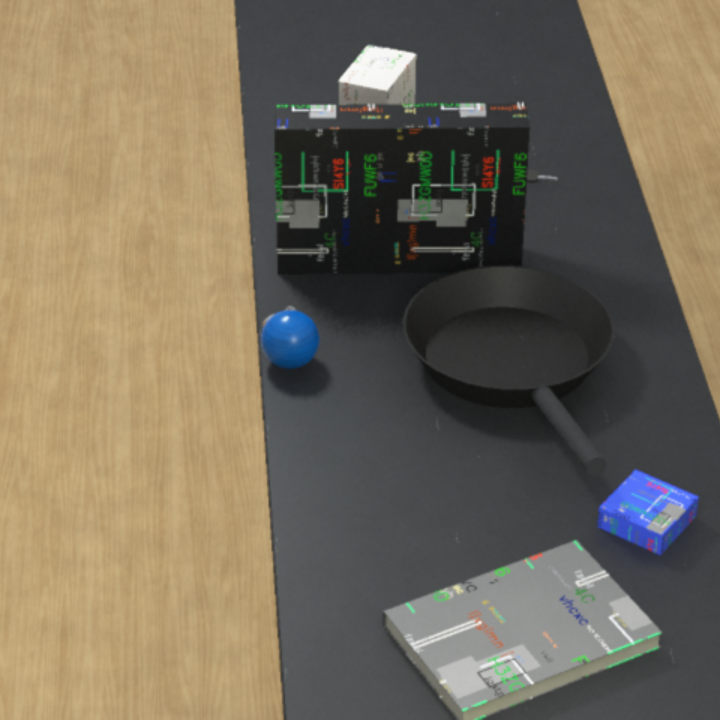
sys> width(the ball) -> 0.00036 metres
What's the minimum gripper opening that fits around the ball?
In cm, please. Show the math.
0.00036 metres can't be right, so I'll go by the picture.
Distance ~ 244.9 cm
Edges: (261, 339), (318, 339)
Span in pixels = 318 - 261 = 57 px
Focal length ~ 2170 px
True span = distance * span in pixels / focal length = 244.9 * 57 / 2170 = 6.4 cm
